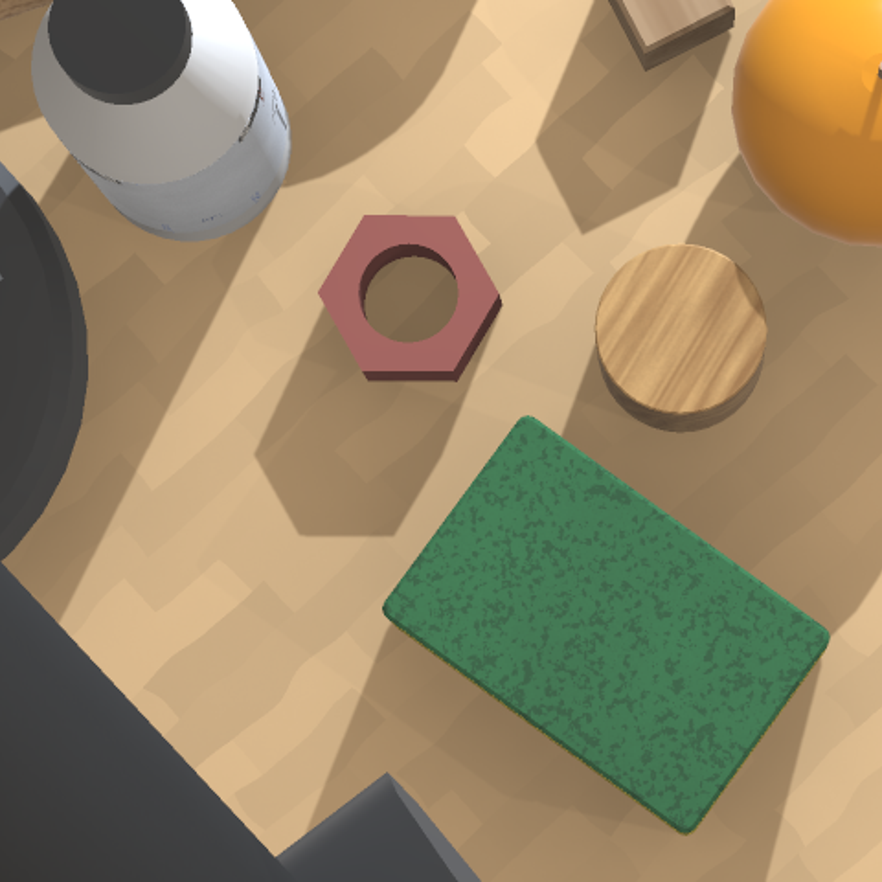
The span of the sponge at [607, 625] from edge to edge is 59 mm.
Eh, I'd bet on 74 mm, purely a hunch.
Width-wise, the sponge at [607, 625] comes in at 59 mm.
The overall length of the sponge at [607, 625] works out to 92 mm.
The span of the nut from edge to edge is 38 mm.
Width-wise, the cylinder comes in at 41 mm.
